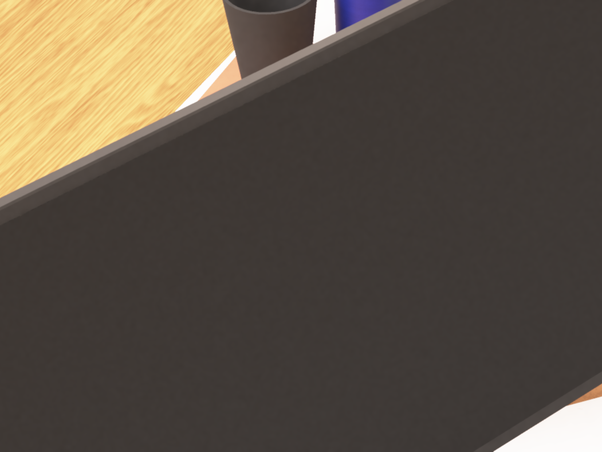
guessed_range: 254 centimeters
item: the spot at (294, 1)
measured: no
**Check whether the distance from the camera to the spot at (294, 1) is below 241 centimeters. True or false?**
True.

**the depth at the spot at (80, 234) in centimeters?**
117 centimeters.

